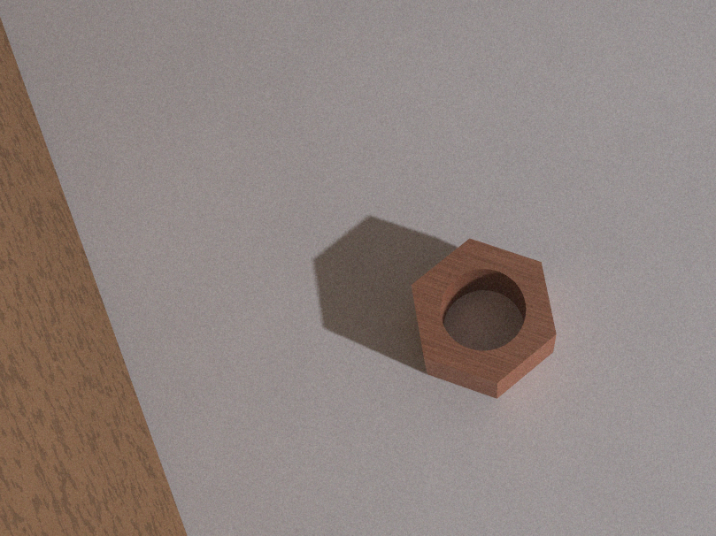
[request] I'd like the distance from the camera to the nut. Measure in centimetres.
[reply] 30.3 cm.
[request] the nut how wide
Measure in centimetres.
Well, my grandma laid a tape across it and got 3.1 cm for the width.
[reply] 3.1 cm.
